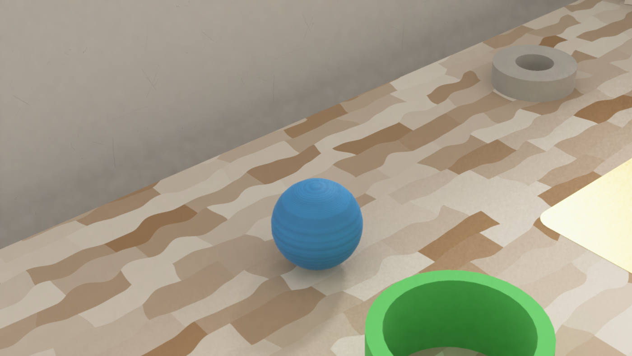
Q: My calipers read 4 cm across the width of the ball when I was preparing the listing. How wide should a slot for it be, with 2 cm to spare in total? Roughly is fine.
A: Going by the figure you gave, it's 6 cm.
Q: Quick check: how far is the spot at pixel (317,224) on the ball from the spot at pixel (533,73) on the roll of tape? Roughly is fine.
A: 22 cm
